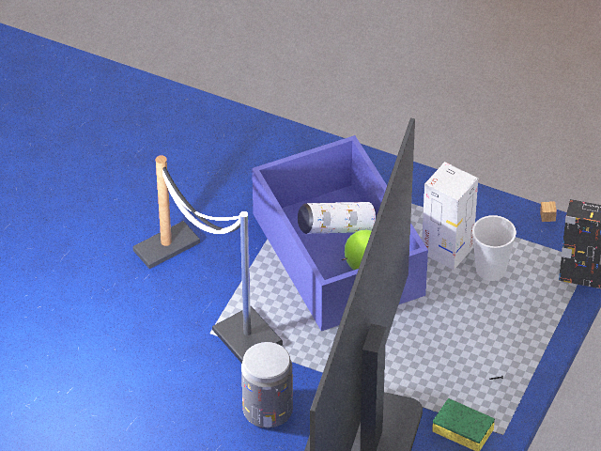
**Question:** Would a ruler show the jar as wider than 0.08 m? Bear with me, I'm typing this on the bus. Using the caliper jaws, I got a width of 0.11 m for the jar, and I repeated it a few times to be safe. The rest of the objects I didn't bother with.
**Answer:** Yes

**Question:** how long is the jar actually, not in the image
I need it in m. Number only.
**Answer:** 0.2

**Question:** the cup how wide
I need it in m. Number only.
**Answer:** 0.08

